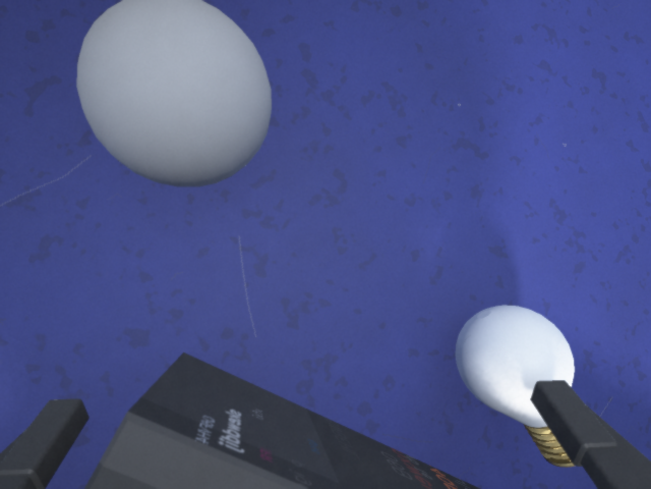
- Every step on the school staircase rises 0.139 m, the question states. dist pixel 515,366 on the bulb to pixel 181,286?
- 0.093 m
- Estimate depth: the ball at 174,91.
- 0.069 m
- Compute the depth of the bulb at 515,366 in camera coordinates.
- 0.092 m
